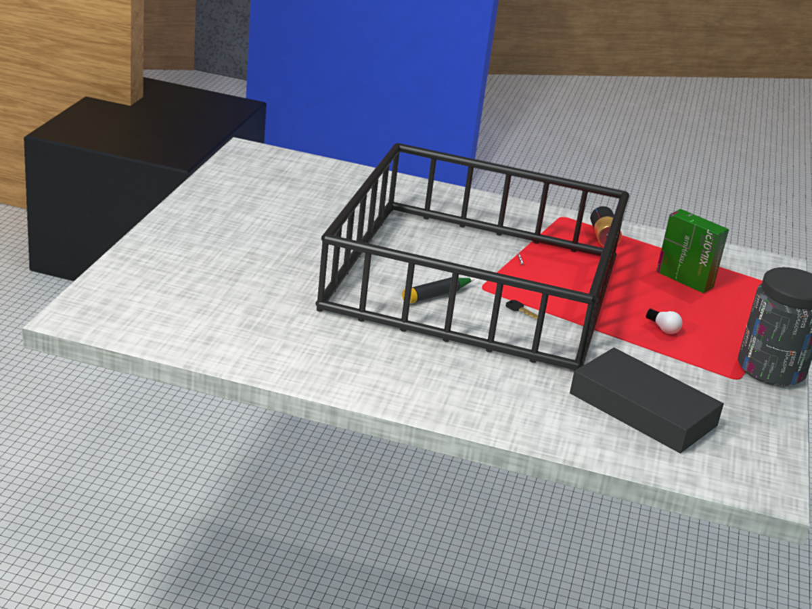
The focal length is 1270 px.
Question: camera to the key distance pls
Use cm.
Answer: 154 centimetres

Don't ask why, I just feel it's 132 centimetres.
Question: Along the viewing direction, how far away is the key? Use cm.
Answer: 154 centimetres

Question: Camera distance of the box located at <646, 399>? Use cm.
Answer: 134 centimetres

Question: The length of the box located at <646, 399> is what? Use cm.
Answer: 15 centimetres

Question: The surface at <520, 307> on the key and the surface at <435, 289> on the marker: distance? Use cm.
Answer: 11 centimetres

